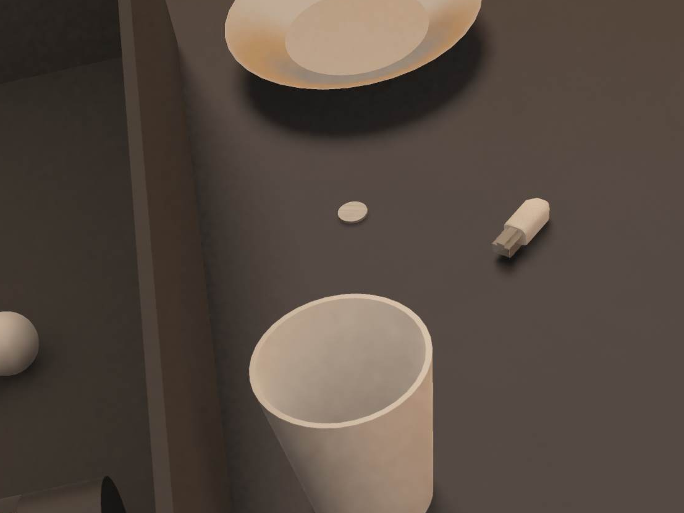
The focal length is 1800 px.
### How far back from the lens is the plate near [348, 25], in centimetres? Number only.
122.5

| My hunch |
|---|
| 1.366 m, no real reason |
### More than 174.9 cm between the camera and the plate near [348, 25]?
No.

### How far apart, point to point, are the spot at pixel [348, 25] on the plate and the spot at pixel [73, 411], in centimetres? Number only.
36.7

